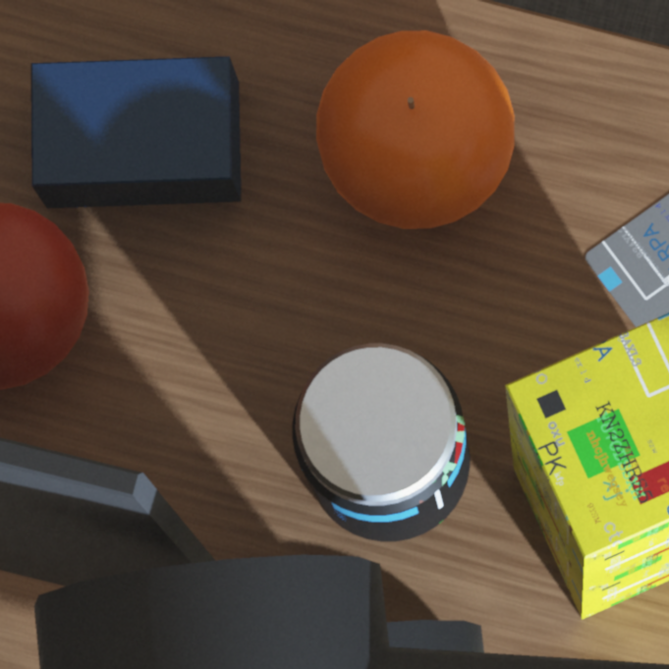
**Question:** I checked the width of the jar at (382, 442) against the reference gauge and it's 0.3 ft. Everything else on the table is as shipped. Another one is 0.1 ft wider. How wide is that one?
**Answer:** Going by the figure you gave, it's 0.4 ft.

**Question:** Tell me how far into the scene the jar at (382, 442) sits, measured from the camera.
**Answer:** 5.9 ft.

